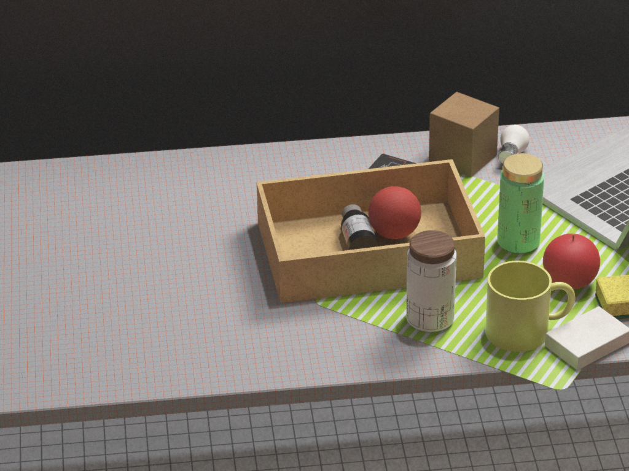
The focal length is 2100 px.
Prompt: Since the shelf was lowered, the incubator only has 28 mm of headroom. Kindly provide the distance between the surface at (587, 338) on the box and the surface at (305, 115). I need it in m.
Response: about 0.83 meters

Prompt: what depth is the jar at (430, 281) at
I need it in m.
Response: about 2.9 meters

